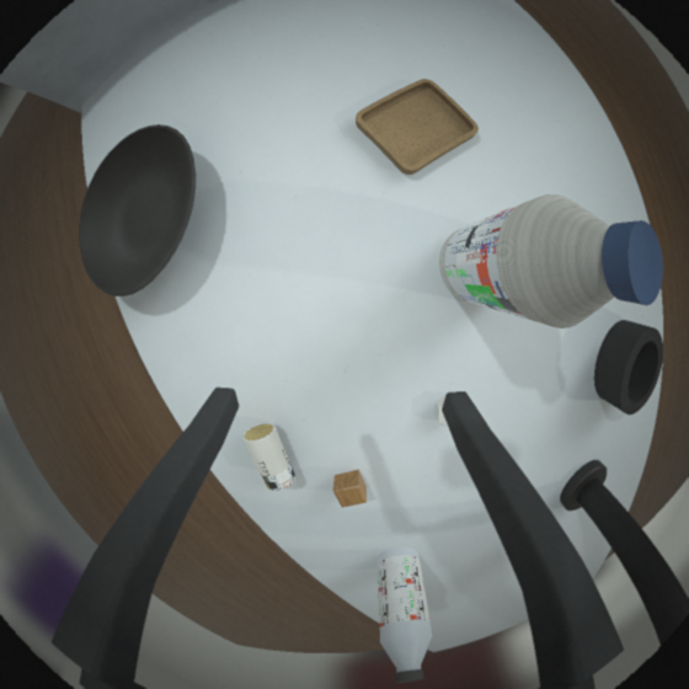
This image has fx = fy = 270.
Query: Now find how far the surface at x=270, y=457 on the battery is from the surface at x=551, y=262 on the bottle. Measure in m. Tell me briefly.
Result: My estimate is 0.247 meters.
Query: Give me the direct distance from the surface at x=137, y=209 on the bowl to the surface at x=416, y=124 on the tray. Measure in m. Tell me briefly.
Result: approx 0.282 meters
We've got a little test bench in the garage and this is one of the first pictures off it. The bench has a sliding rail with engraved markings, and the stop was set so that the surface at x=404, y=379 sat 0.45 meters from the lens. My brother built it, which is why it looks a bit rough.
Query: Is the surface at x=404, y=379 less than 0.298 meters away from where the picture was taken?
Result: No.
